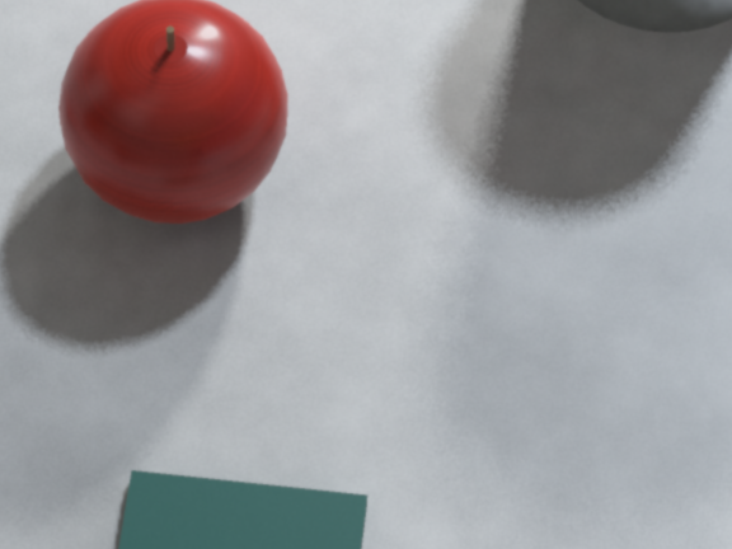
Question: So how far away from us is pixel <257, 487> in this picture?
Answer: Approximately 1.24 m

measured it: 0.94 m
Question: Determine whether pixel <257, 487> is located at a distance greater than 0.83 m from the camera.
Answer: Yep

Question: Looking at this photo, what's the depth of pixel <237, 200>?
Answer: Approximately 0.96 m

